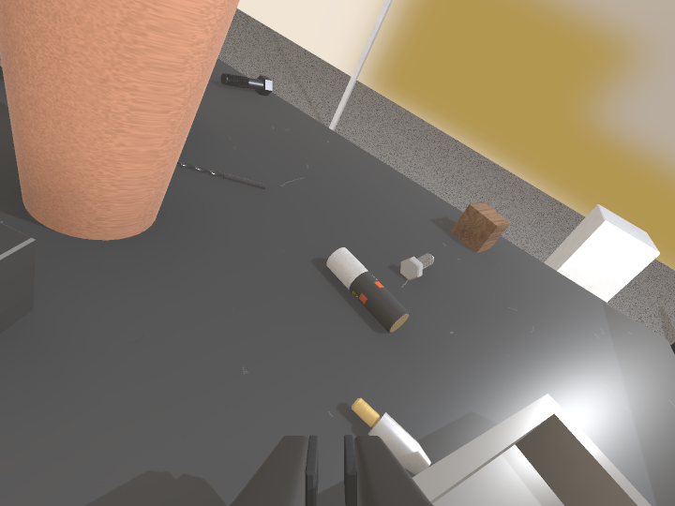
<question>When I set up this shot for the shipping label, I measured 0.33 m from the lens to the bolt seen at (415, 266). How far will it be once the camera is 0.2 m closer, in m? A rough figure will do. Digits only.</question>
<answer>0.13</answer>
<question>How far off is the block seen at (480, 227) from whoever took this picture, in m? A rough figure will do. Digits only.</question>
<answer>0.43</answer>
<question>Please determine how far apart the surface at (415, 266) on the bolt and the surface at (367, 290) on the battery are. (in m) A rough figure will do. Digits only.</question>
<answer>0.07</answer>
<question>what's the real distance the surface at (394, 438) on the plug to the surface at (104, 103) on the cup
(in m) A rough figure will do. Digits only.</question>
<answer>0.2</answer>
